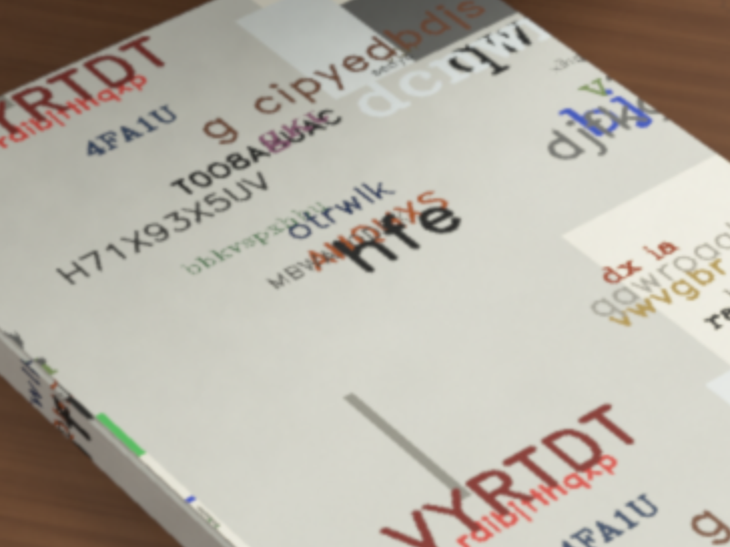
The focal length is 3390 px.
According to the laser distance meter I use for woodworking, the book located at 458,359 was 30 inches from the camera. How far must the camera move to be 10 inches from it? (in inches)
20
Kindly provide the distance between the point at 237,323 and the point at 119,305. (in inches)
1.1
